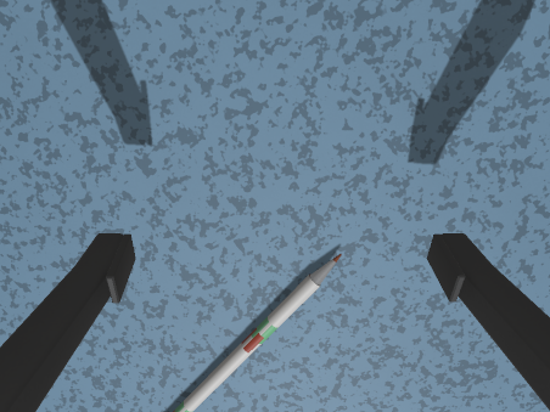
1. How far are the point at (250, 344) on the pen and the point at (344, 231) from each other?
about 7 centimetres
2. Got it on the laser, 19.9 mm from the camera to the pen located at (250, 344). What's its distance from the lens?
Roughly 19.9 centimetres. The 19.9 mm figure must have the wrong number or unit.
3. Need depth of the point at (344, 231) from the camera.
about 18.8 centimetres
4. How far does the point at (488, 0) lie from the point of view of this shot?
about 15.8 centimetres
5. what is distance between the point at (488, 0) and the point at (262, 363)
about 18.5 centimetres
